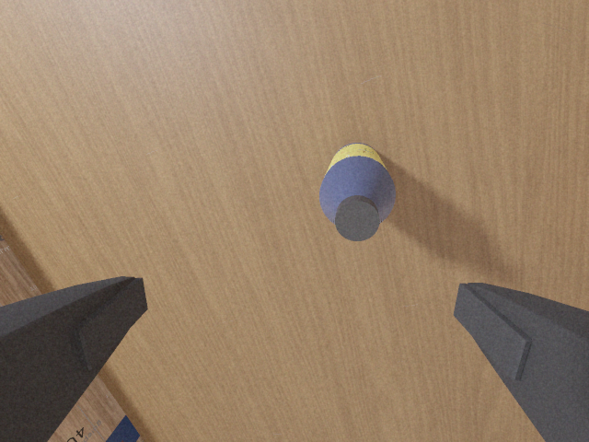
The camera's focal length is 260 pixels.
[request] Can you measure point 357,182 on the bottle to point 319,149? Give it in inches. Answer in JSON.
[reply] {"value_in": 6.6}
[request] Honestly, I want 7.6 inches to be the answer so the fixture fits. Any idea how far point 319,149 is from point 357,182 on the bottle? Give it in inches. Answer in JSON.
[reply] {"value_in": 6.6}
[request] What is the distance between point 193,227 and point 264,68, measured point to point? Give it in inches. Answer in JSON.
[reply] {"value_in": 10.5}
